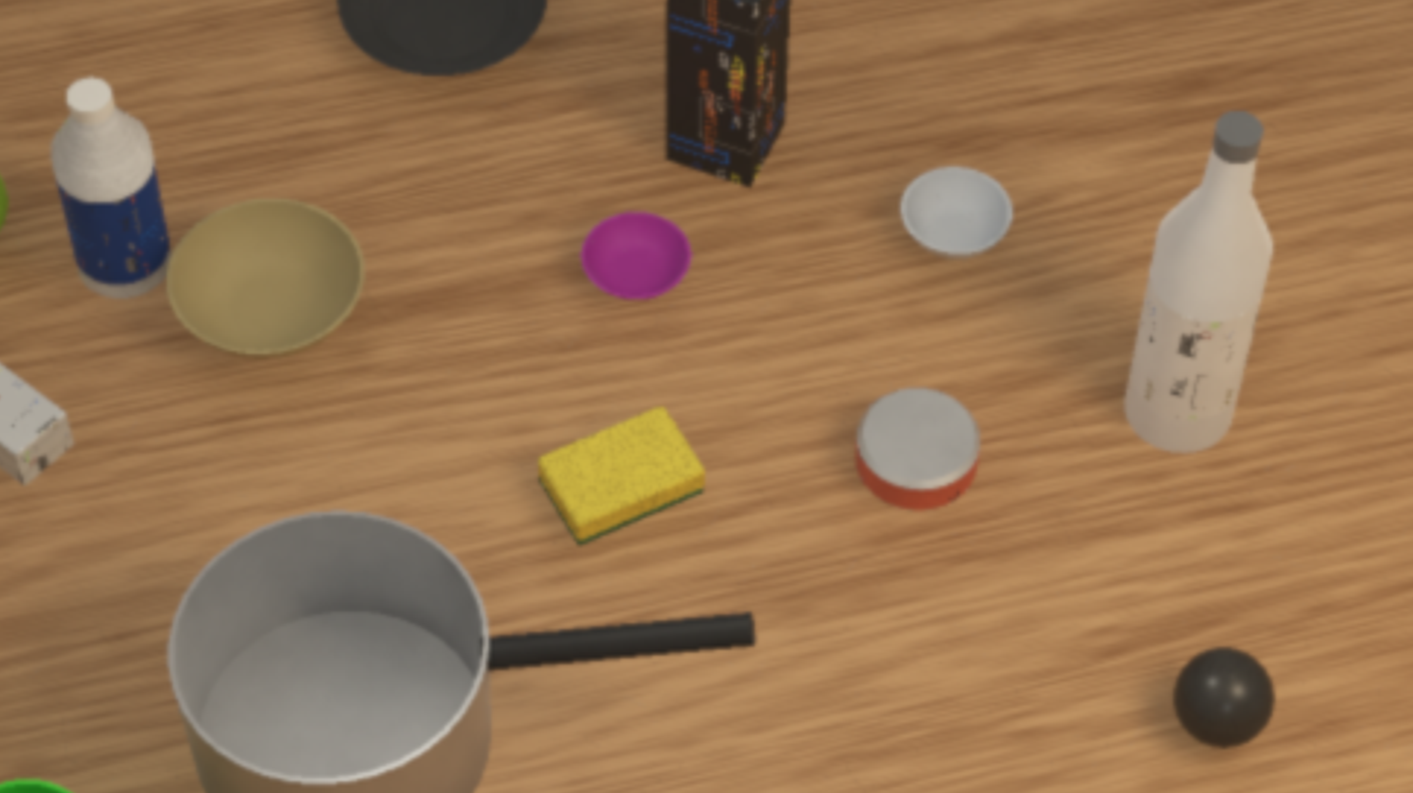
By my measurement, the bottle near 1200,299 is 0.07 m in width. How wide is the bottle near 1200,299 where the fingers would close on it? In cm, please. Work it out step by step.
Real span = 7.0 cm, as given
No estimate is needed, so the answer is 7.0 cm.
